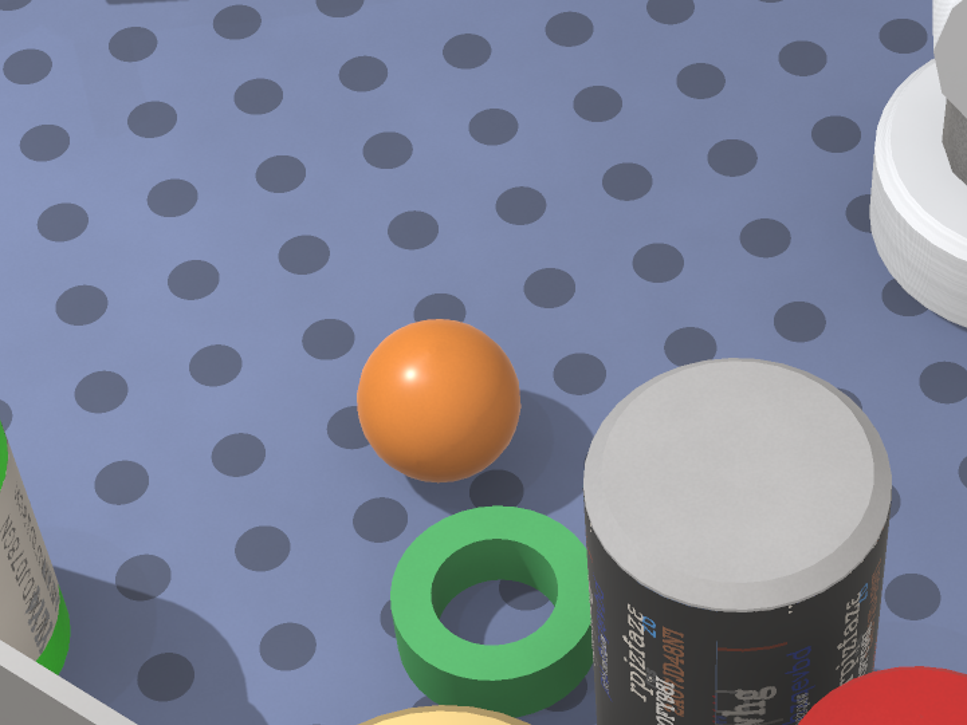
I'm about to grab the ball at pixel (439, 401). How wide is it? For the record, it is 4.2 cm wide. Using the given value, 4.2 cm.
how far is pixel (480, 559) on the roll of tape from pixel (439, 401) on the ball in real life 4.2 cm
